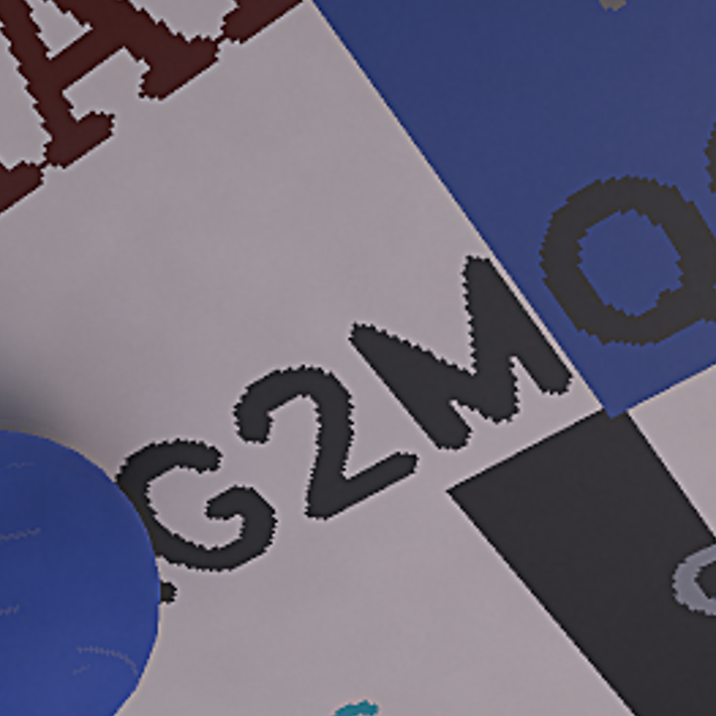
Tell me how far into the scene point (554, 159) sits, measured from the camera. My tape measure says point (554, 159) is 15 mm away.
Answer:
Roughly 15.4 centimeters. The 15 mm figure must have the wrong number or unit.
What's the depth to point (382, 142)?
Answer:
15.1 centimeters
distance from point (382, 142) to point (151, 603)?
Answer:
5.7 centimeters
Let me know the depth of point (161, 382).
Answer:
16.7 centimeters
